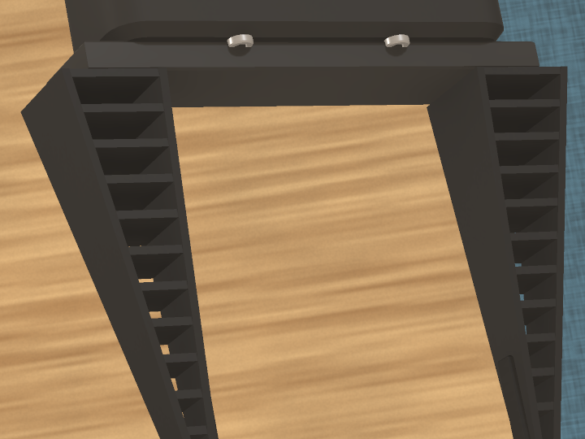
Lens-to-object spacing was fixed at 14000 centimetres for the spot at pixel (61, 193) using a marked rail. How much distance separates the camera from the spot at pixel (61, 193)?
It looks closer to 54.6 centimetres, so I'd double-check that 14000 centimetres.

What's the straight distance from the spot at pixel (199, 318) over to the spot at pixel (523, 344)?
That's roughly 6.9 centimetres.

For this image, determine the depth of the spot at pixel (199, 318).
I'd say 53.4 centimetres.

